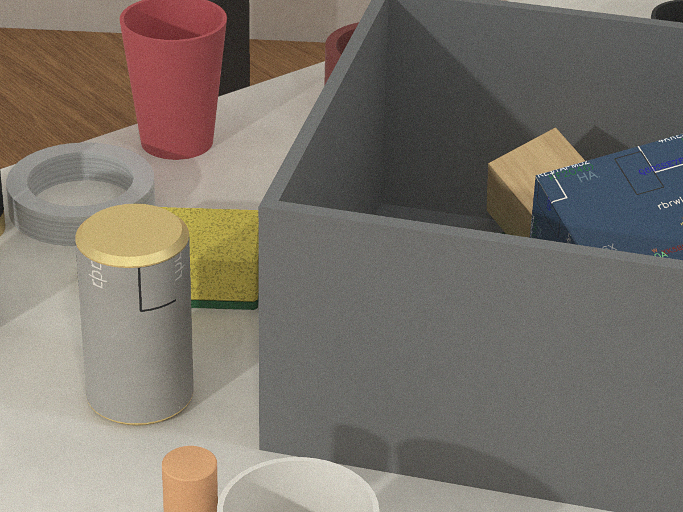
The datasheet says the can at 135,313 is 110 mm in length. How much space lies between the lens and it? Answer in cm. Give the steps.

Actual size = 11.0 cm (as stated)
Opposite edges: (131, 203), (138, 424)
Size in pixels = sqrt((138 - 131)^2 + (424 - 203)^2) = 221 px
Focal length ≈ 1780 px
Distance from the camera = focal length * actual size / size in pixels = 1780 * 11.0 / 221 = 88.6 cm
